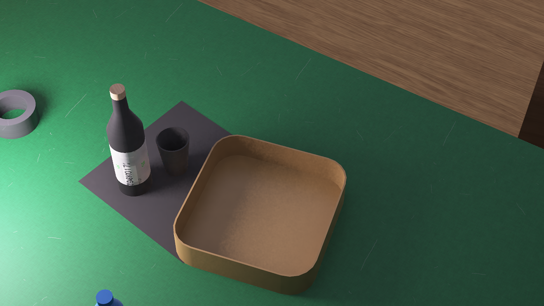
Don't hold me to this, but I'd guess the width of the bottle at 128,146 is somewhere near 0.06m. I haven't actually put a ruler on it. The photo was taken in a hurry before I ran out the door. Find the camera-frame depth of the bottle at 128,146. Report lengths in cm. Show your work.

Actual span ≈ 7.4 cm
Opposite edges: (109, 143), (144, 136)
Apparent span = sqrt((144 - 109)^2 + (143 - 136)^2) = 36 px
Focal length ≈ 870 px
Distance from the camera = focal length * actual span / apparent span = 870 * 7.4 / 36 = 178.8 cm
